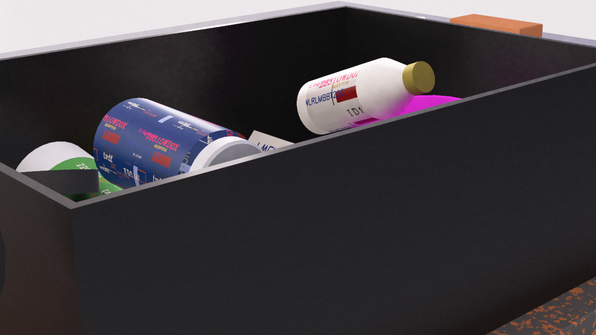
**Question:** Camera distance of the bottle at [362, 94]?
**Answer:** 900 mm

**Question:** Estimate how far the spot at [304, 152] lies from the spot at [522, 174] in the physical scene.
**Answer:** 261 mm

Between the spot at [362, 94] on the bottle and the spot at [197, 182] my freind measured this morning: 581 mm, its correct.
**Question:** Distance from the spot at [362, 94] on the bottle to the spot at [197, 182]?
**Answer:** 581 mm

